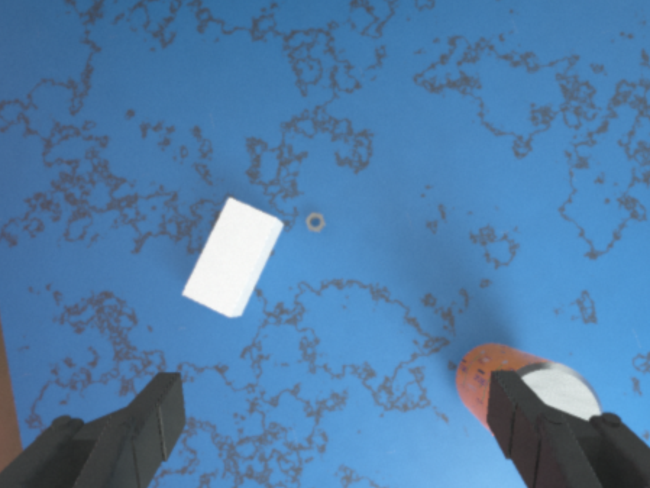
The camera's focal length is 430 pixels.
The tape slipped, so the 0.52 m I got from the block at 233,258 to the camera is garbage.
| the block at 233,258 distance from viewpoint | 0.382 m |
